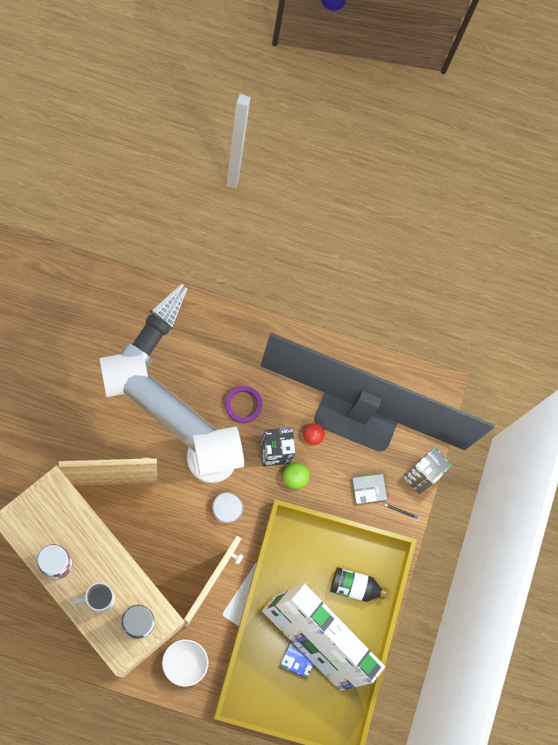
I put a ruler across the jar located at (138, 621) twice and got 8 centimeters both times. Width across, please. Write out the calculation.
Actual size = 8.0 cm (given)
Answer: 8.0 cm
